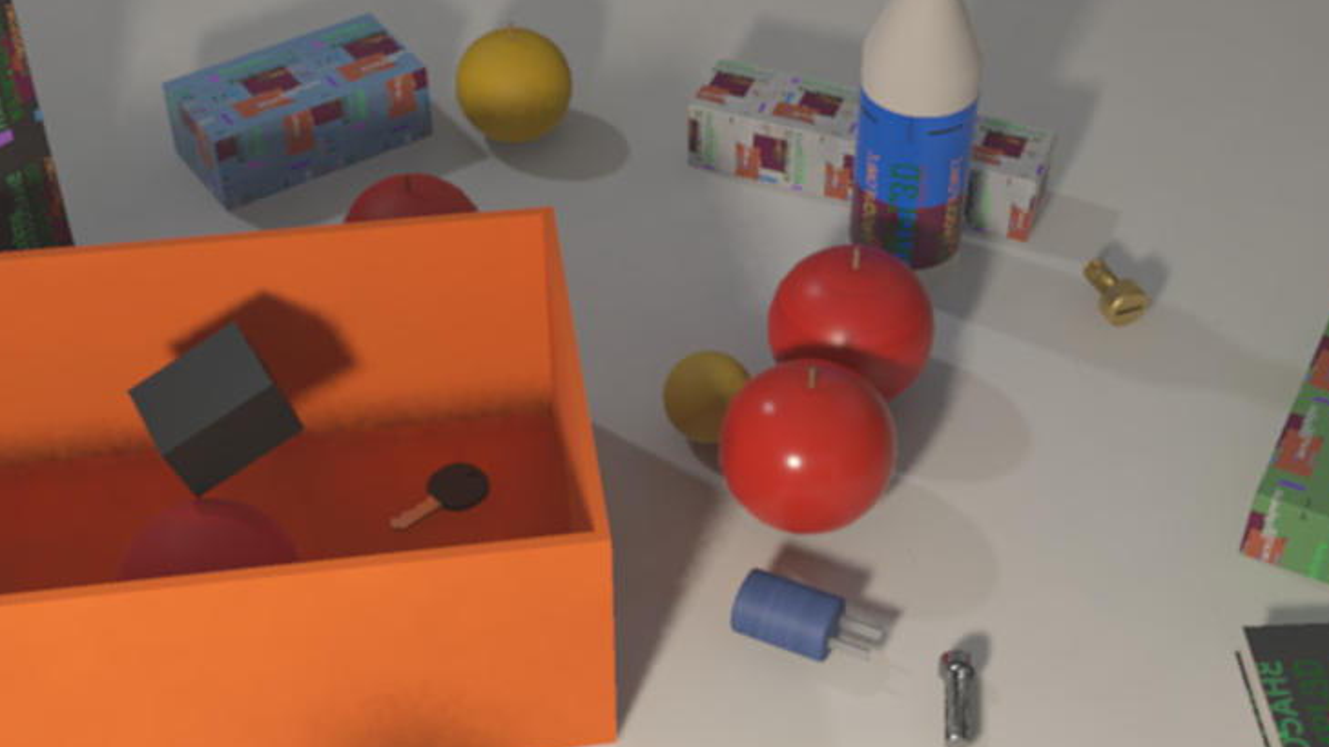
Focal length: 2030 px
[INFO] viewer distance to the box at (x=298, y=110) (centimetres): 105
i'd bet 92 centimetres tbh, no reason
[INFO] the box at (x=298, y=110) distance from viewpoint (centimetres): 105
